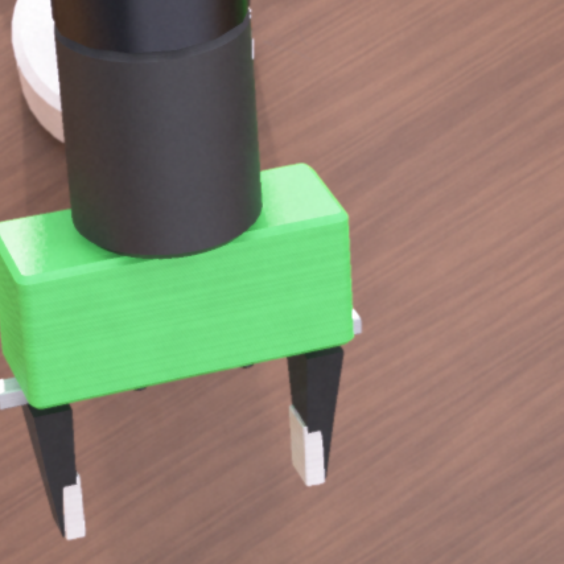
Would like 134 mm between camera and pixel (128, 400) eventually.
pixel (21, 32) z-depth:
1324 mm
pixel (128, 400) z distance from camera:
1283 mm
